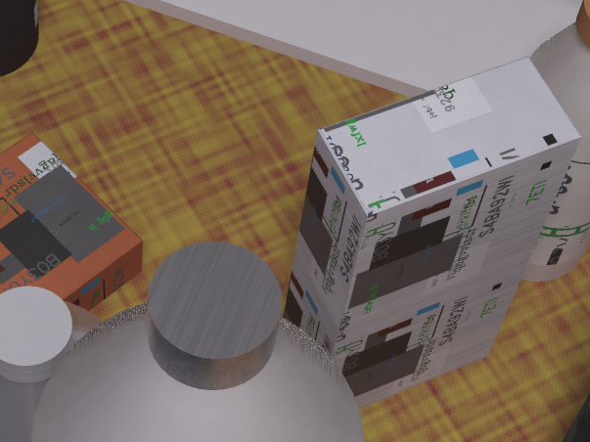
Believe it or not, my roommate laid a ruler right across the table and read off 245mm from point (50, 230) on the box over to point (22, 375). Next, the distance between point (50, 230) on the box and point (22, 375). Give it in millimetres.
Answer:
245mm.
